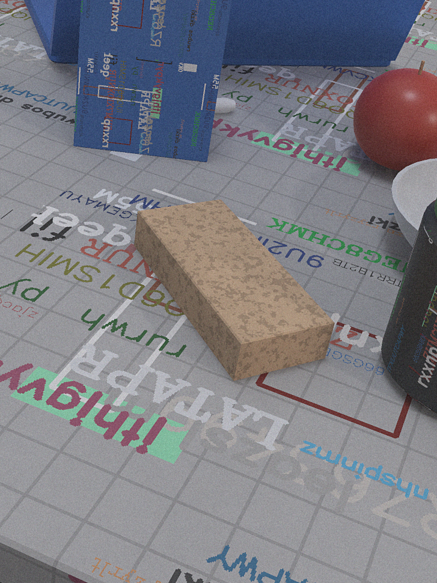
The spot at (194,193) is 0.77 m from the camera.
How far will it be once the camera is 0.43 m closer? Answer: 0.34 m.
